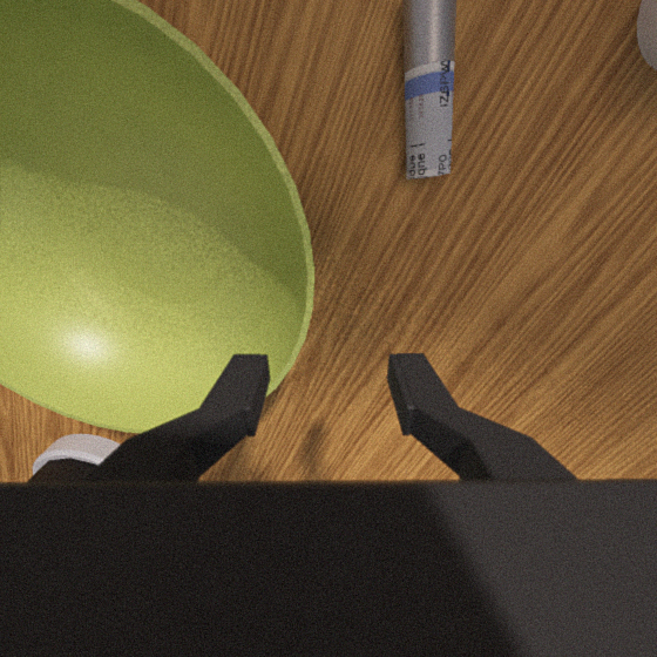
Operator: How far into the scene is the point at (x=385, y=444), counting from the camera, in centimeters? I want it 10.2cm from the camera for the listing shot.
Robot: 25.7 centimetres
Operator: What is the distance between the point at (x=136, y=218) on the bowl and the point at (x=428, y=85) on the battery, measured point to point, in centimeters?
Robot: 16.5 centimetres
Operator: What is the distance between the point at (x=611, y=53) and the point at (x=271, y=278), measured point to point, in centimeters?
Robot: 19.1 centimetres
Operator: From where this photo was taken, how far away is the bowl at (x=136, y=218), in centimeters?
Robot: 17.6 centimetres
